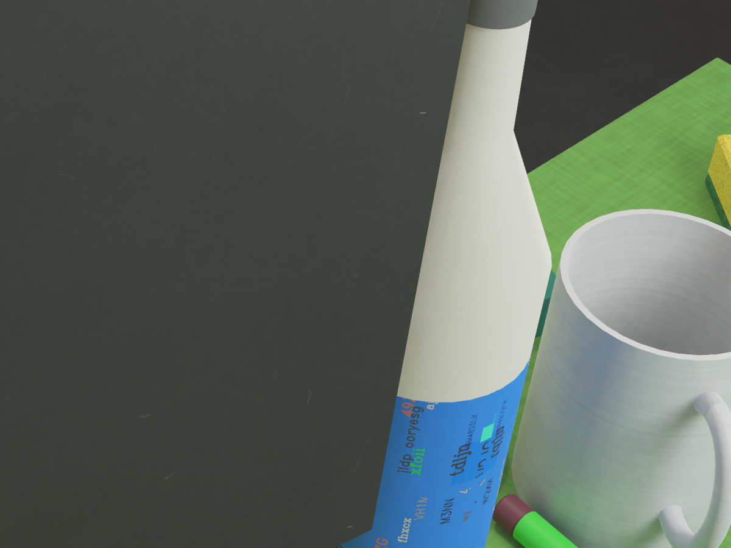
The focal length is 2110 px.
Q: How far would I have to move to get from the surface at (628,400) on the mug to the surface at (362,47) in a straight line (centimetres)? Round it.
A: 32cm
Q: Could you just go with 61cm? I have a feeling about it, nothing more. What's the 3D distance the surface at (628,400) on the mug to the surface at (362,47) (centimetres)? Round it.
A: 32cm
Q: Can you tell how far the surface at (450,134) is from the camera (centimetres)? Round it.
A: 66cm
